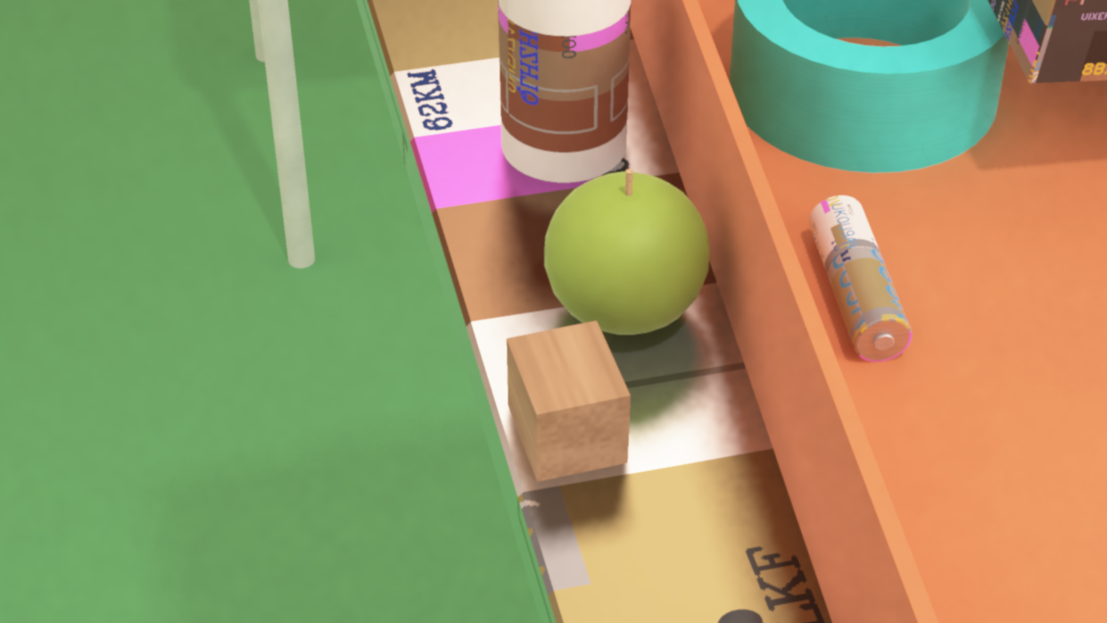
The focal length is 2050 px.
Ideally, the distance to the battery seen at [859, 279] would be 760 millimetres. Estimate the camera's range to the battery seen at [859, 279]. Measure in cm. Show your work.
Real span ≈ 2.0 cm
Opposite edges: (832, 288), (886, 268)
Apparent span = √((886 − 832)² + (288 − 268)²) = 58 px
Distance = focal length × real span / apparent span = 2050 × 2.0 / 58 = 70.7 cm
